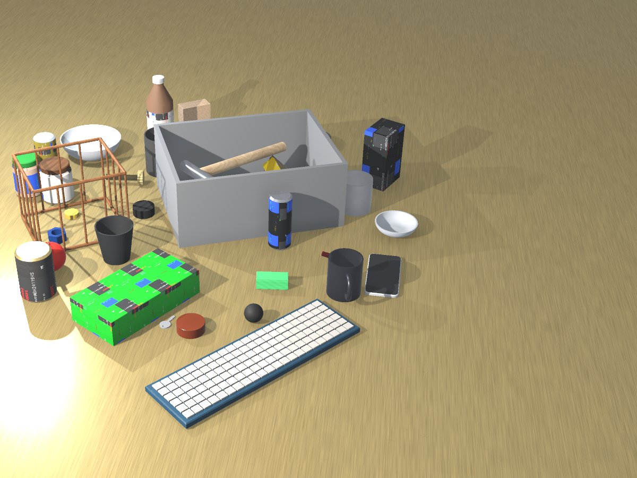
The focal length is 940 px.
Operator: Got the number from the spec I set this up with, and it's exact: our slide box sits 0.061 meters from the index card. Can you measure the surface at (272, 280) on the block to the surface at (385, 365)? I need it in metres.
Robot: 0.33 meters
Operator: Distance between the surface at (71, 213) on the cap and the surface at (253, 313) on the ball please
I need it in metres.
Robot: 0.6 meters
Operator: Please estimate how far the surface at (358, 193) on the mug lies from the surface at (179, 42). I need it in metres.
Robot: 1.22 meters
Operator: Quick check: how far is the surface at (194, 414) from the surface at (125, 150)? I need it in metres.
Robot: 1.06 meters
